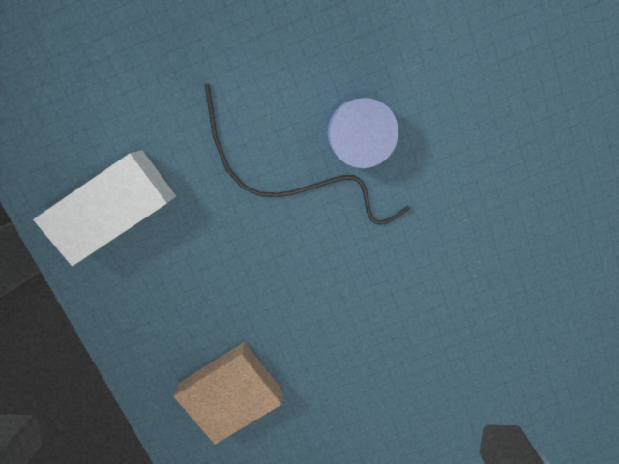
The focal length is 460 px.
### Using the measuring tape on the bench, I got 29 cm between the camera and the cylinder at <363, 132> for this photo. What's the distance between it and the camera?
29 cm

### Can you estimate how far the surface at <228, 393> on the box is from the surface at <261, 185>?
15.5 cm

